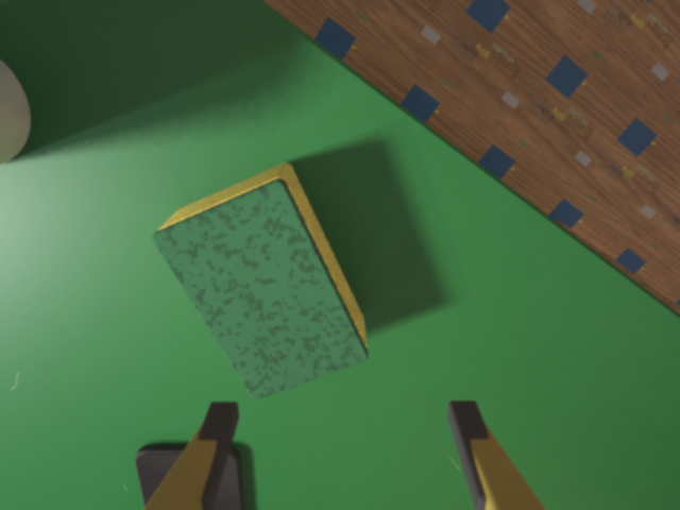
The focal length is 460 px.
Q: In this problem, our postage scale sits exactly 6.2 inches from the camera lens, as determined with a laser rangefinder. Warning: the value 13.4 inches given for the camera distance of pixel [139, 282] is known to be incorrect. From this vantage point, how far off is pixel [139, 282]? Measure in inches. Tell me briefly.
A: Close to 10.5 inches.
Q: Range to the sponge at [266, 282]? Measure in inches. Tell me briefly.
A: 8.8 inches or so.
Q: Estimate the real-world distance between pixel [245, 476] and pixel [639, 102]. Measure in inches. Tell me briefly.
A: It's about 35.3 inches.
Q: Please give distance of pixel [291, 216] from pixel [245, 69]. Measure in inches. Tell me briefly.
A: roughly 3 inches
